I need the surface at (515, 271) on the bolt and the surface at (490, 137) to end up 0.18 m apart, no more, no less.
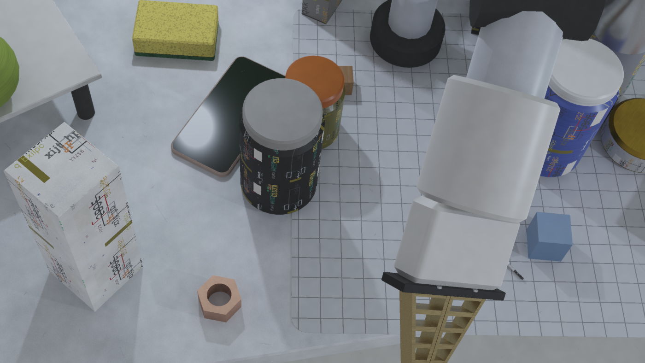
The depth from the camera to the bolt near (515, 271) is 0.94 m.
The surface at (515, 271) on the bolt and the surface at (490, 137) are 0.43 m apart.
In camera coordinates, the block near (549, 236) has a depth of 0.92 m.
